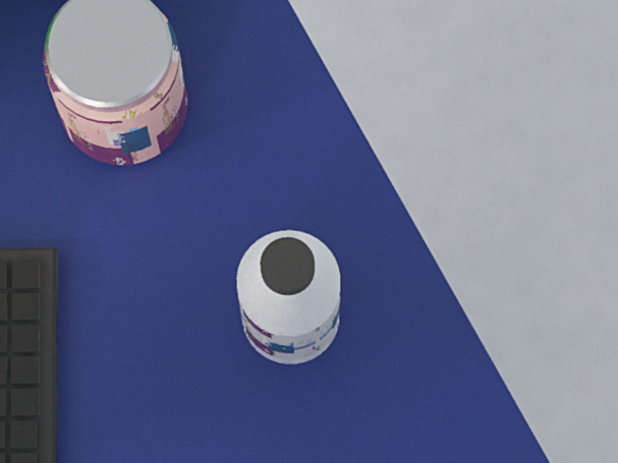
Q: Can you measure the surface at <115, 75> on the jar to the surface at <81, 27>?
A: About 0.1 ft
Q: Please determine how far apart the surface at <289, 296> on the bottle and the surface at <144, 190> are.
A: About 0.6 ft
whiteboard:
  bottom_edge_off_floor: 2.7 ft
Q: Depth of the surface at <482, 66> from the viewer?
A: About 7.5 ft
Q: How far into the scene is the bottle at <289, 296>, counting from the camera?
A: About 4.7 ft
